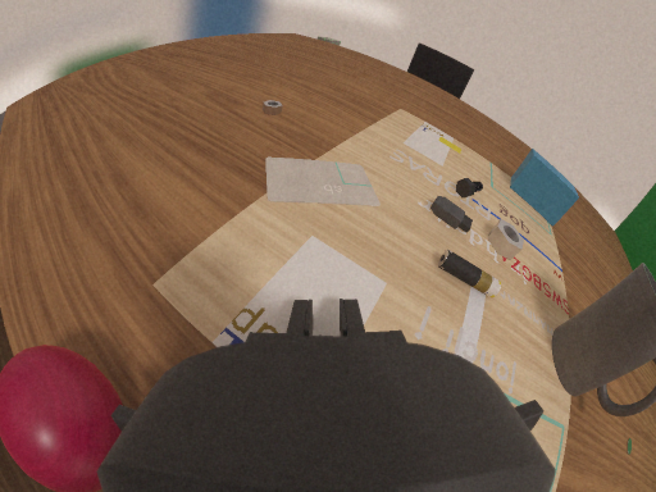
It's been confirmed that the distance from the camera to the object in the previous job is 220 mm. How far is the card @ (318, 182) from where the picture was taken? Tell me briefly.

The depth is 197 mm.

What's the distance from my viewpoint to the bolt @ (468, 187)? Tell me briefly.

I'd say 236 mm.

